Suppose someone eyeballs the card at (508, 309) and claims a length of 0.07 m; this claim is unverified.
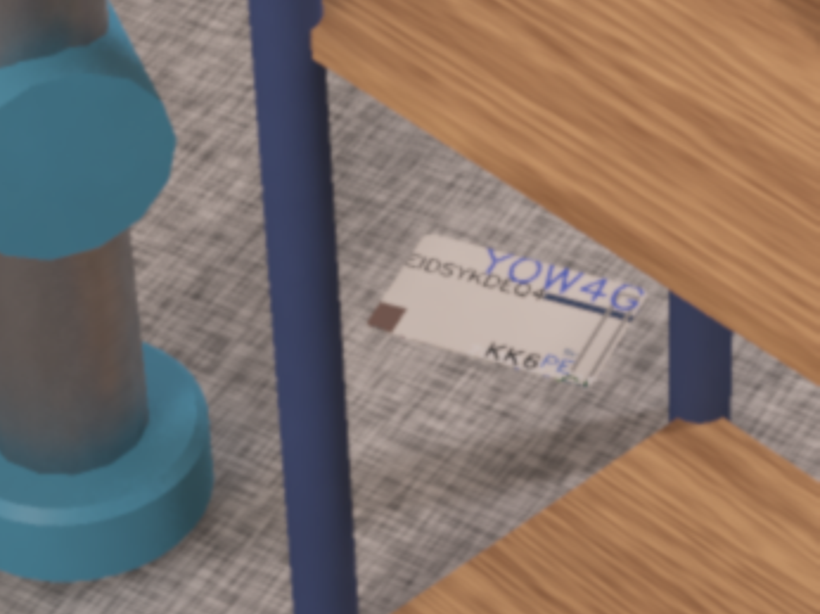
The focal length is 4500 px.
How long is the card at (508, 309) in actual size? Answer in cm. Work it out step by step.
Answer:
Distance from the camera ≈ 159.9 cm
Edges: (397, 279), (618, 339)
Apparent span = √((618 − 397)² + (339 − 279)²) = 229 px
True span = distance from the camera × apparent span / focal length = 159.9 × 229 / 4500 = 8.1 cm
